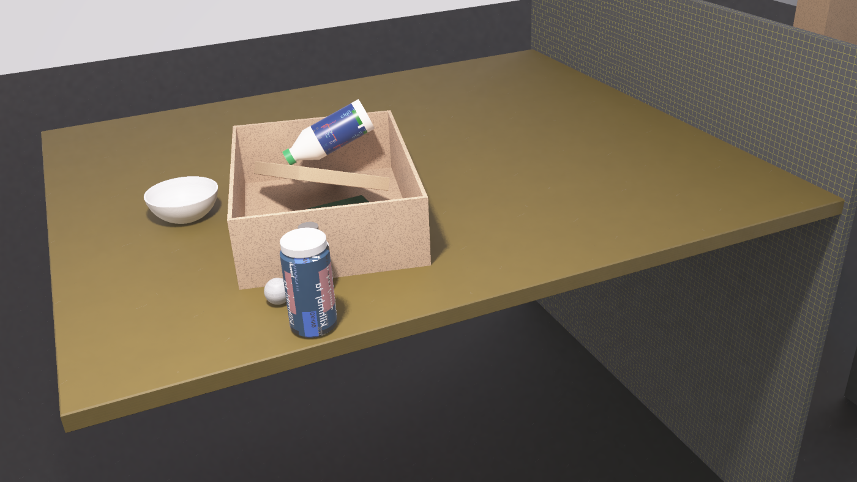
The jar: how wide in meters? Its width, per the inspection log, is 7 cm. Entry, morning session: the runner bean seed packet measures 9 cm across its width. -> 0.07 metres
